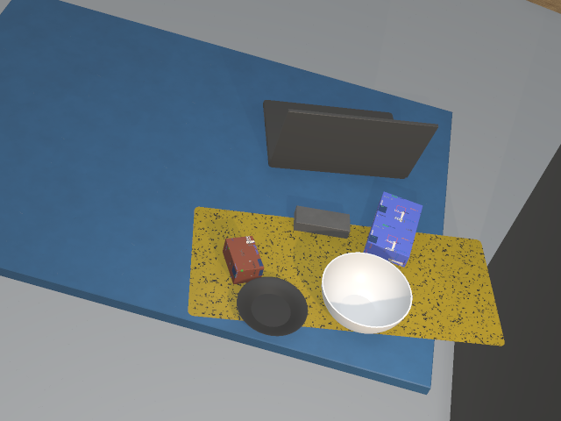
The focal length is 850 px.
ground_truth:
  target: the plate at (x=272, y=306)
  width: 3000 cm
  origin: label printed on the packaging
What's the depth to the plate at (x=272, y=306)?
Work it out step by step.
3000 cm can't be right, so I'll go by the picture.
Actual size ~ 14.5 cm
Edges: (237, 306), (307, 306)
Size in pixels = 307 - 237 = 70 px
Depth = focal length * actual size / size in pixels = 850 * 14.5 / 70 = 176.1 cm
